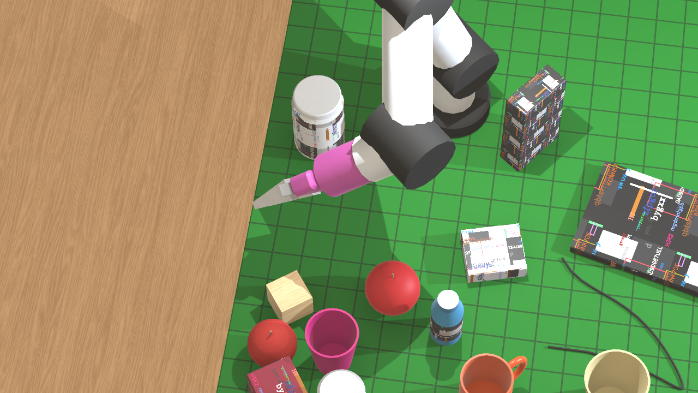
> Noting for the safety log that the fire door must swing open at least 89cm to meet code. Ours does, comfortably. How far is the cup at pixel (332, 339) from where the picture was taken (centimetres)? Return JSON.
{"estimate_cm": 278}
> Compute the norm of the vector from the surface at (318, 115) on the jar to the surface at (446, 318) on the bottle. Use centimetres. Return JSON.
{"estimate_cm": 36}
